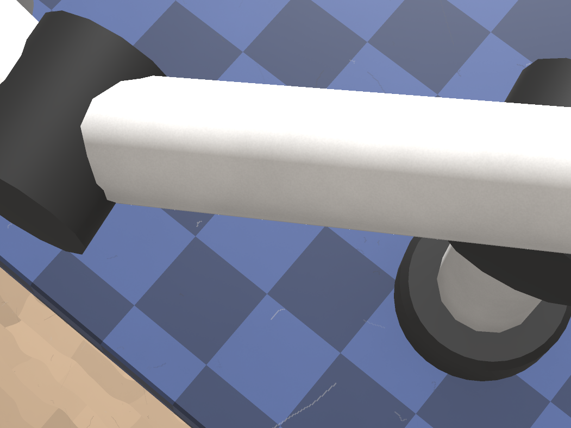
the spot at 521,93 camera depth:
556 mm
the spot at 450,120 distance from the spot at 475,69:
295 mm
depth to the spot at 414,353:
733 mm
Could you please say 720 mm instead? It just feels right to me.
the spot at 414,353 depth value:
733 mm
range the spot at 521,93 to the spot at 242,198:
124 mm
